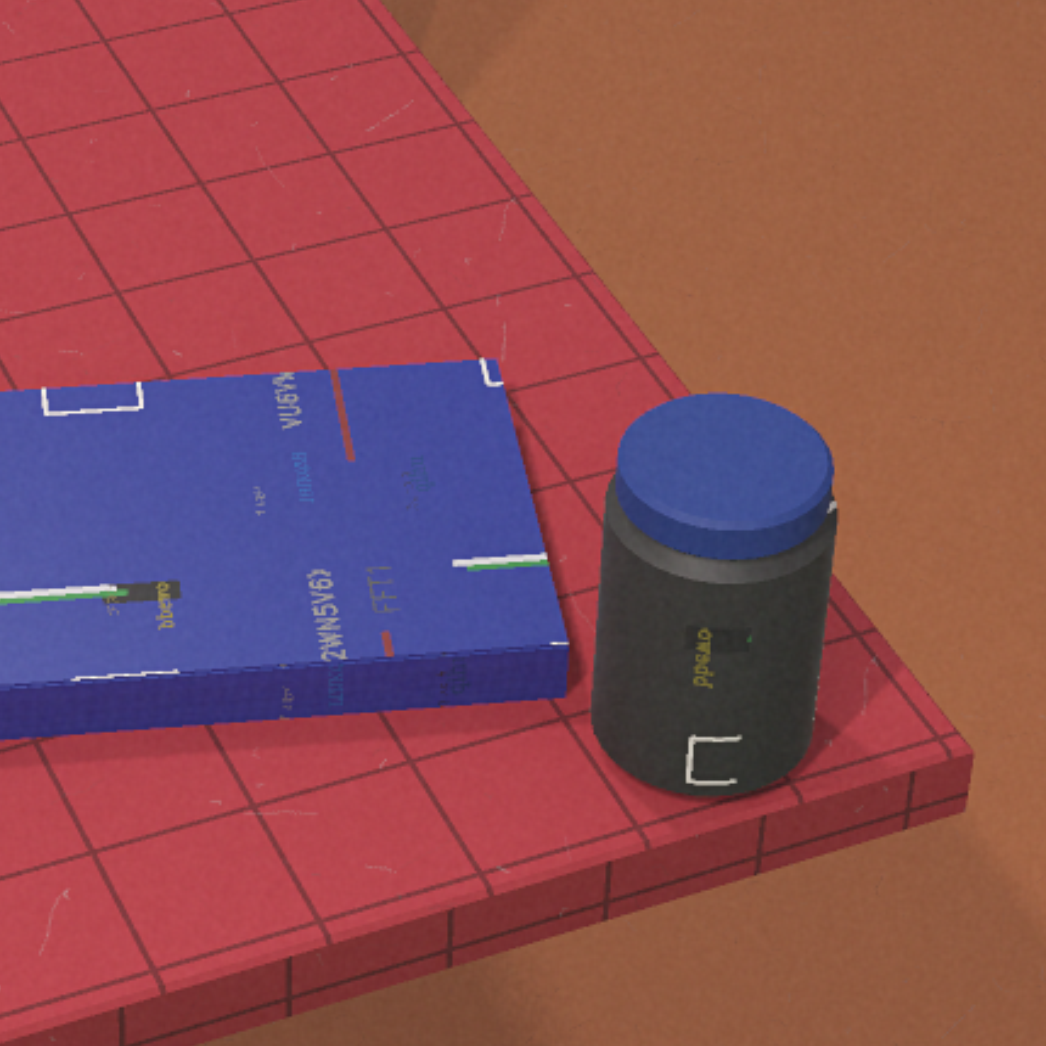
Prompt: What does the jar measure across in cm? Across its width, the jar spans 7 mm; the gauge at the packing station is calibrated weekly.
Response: It looks closer to 7 centimeters, so I'd double-check that 7 mm.

